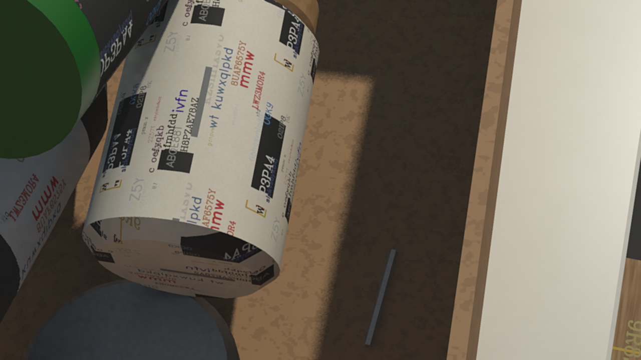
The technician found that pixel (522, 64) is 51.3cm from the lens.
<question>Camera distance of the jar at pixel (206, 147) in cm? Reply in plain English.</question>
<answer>The camera is 38.2cm from the jar at pixel (206, 147).</answer>
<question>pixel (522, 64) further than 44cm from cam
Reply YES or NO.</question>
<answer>YES</answer>
